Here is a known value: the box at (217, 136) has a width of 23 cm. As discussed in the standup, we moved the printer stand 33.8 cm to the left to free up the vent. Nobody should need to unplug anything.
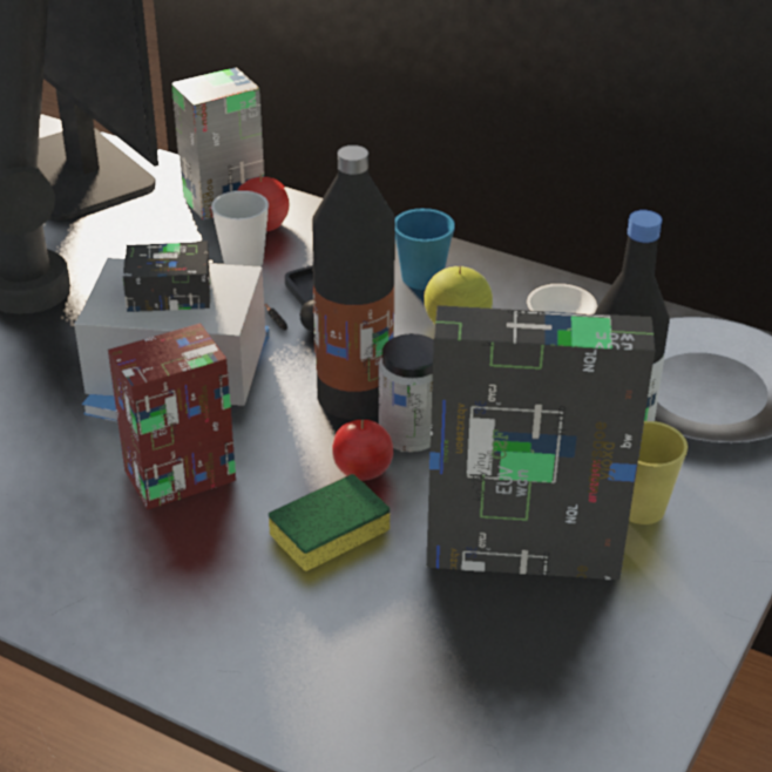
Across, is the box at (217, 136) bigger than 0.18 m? Yes
